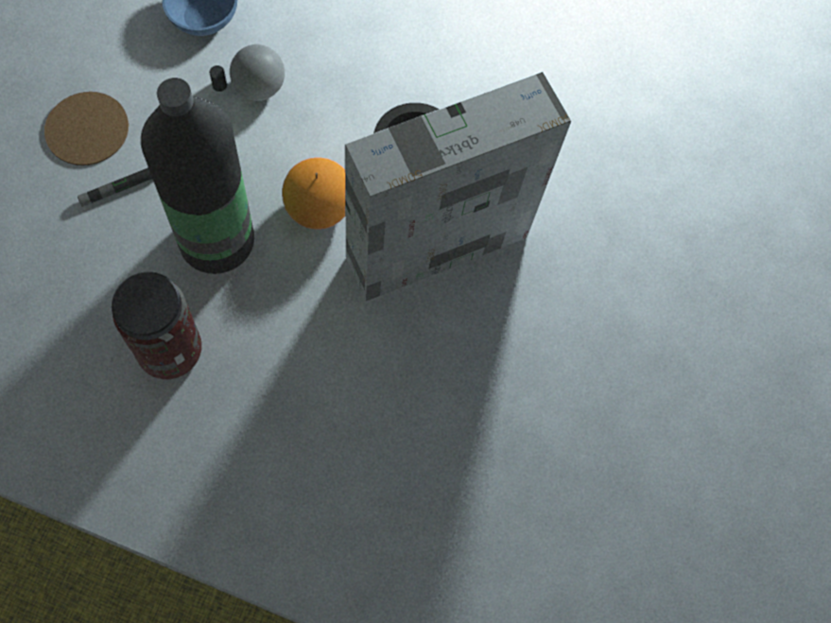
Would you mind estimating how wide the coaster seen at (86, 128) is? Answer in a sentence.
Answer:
I'd estimate 100 millimetres.
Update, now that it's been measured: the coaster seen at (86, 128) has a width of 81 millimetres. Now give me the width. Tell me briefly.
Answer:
81 millimetres
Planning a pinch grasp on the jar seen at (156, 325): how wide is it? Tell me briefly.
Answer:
55 millimetres wide.
